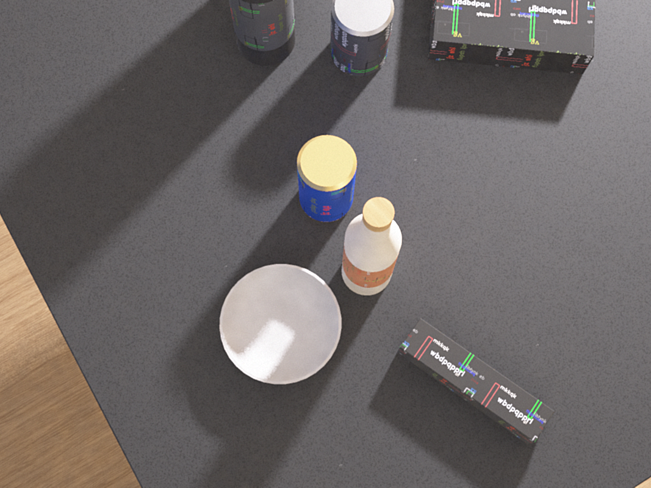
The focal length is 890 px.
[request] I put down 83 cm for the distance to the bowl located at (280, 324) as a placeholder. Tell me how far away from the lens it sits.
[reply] Approx. 104.9 cm.
